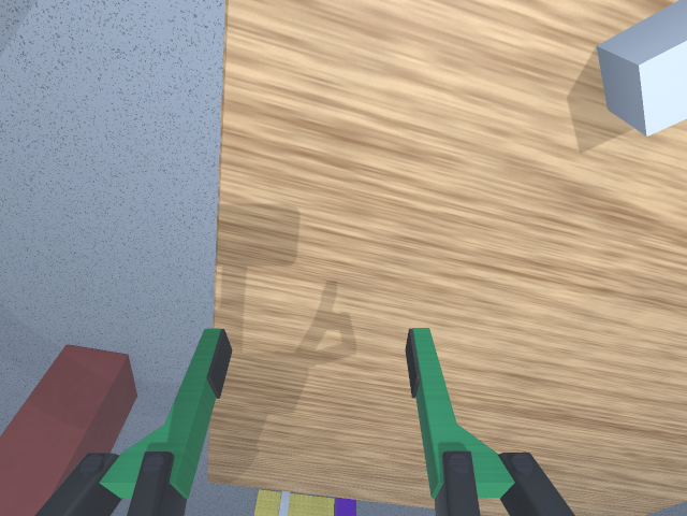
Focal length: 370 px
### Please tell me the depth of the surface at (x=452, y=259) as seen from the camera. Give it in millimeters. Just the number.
280

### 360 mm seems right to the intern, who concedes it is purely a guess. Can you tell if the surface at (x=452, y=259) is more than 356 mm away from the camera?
No

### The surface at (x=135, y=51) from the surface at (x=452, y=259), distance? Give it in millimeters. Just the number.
801

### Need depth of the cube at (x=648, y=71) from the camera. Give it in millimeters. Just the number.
158

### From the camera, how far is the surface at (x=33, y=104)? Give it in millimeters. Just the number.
819

